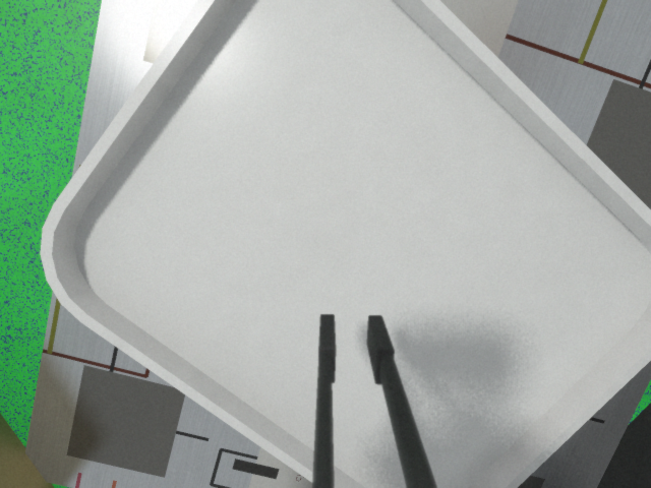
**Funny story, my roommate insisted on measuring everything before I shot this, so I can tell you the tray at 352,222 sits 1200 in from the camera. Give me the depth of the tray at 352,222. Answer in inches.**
About 7 in, going by the photo. Is 1200 in a typo?

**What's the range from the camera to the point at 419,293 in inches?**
approx. 8 in

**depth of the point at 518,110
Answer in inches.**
approx. 7 in

